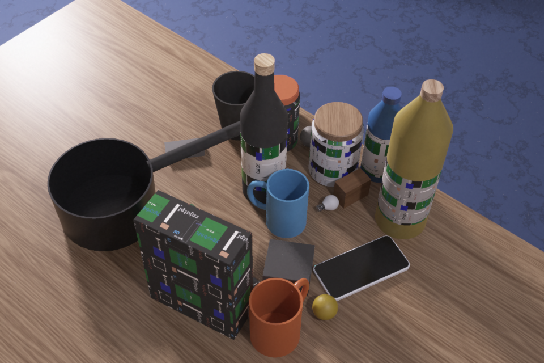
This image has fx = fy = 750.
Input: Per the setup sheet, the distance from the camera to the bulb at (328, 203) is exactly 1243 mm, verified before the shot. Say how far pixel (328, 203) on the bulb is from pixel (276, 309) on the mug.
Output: Measured in 3D, the distance from pixel (328, 203) on the bulb to pixel (276, 309) on the mug is 214 mm.
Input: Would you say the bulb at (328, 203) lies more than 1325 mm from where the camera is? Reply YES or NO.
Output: NO
